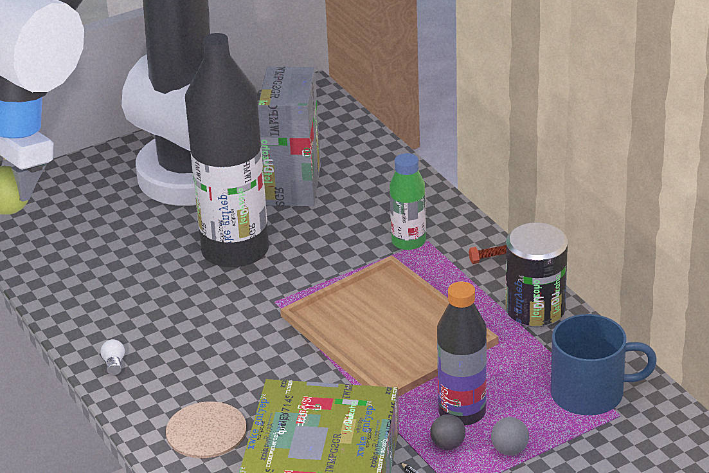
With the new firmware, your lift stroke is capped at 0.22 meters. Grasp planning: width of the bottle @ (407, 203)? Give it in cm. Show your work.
Distance from the camera ≈ 240.8 cm
Edges: (390, 202), (425, 200)
Span in pixels = √((425 − 390)² + (202 − 200)²) = 35 px
Focal length ≈ 1890 px
Actual span = distance from the camera × span in pixels ÷ focal length = 240.8 × 35 ÷ 1890 = 4.5 cm
